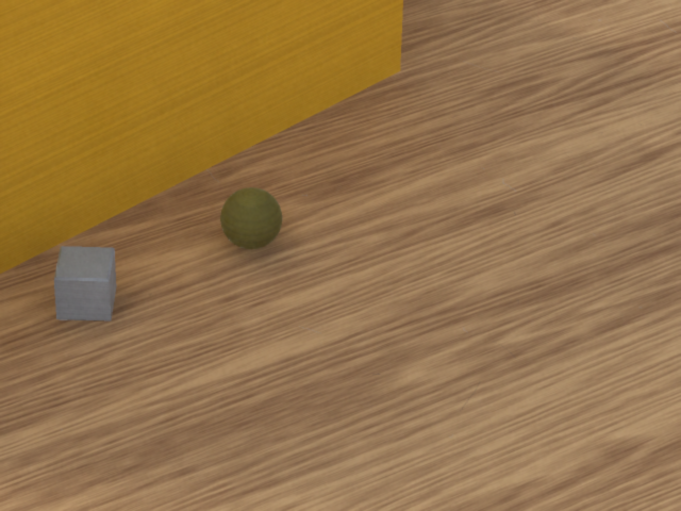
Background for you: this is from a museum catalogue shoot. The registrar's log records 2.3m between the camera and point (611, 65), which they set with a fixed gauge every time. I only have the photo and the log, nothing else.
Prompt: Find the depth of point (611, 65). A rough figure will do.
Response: 2.3m

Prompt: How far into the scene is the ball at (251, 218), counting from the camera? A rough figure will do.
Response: approximately 2m

